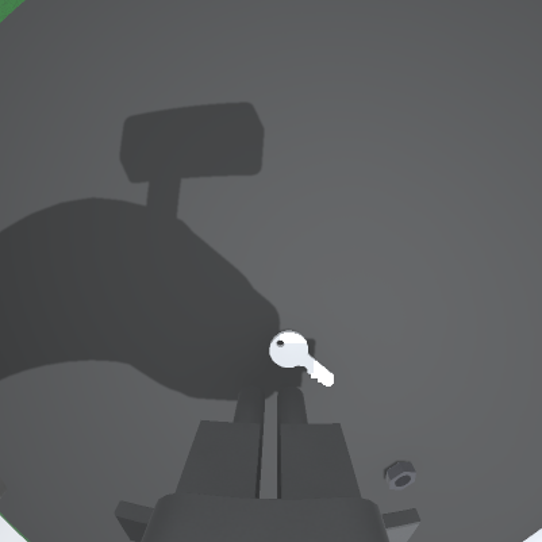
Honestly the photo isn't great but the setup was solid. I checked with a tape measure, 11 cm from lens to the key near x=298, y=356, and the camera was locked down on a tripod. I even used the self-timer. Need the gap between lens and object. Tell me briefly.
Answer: Based on your figure, 11 cm.
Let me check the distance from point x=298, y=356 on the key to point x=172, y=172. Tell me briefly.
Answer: It comes to 8.7 cm.
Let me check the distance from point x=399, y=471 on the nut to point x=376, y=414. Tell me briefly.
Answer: Straight line: 4.4 cm.
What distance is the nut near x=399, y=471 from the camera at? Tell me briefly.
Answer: Depth: 11.7 cm.
